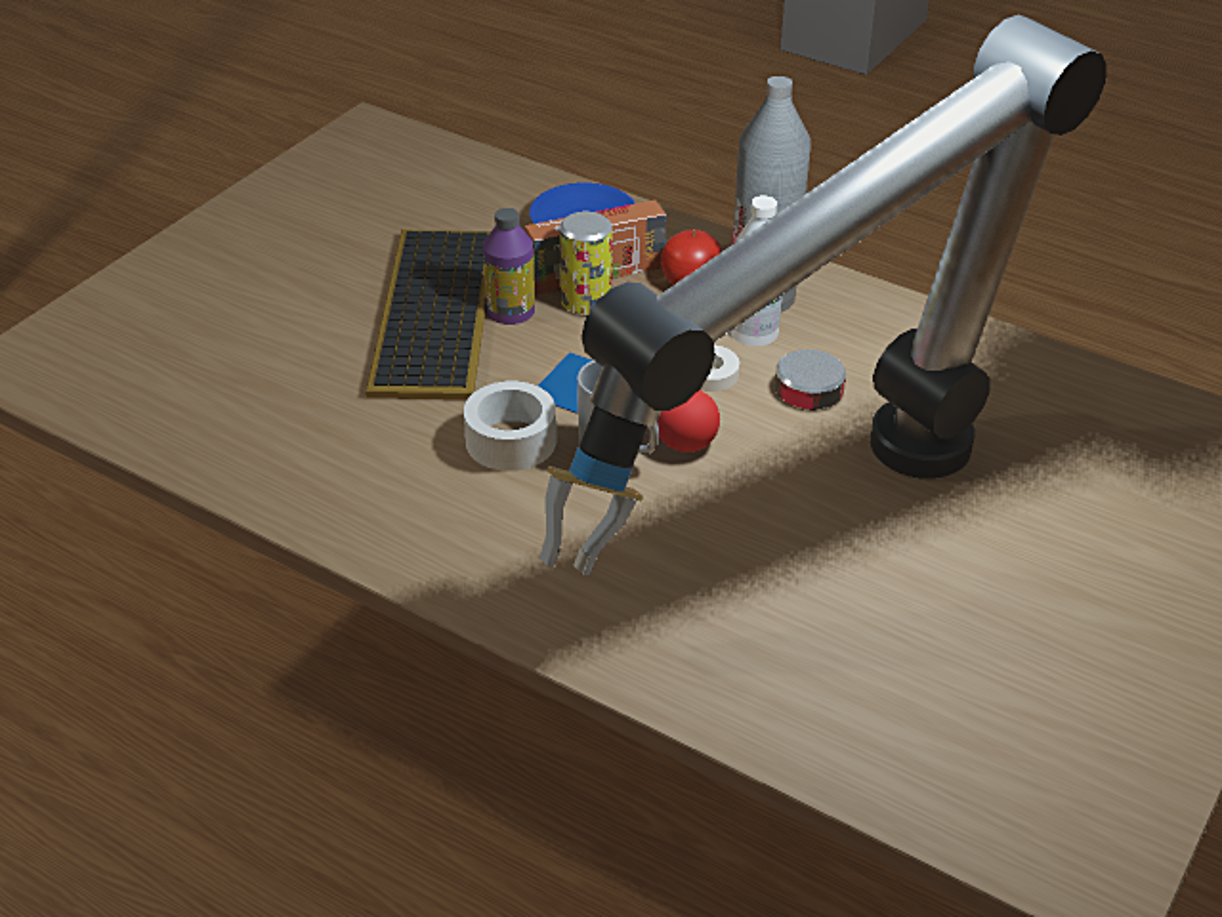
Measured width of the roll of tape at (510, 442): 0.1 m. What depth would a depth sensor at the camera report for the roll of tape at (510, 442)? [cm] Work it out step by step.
Real span = 10.0 cm (your figure)
Endpoints: (464, 426), (554, 426)
Span in pixels = 554 − 464 = 90 px
Focal length ≈ 1650 px
Distance from the camera = focal length × real span ÷ span in pixels = 1650 × 10.0 ÷ 90 = 183.3 cm
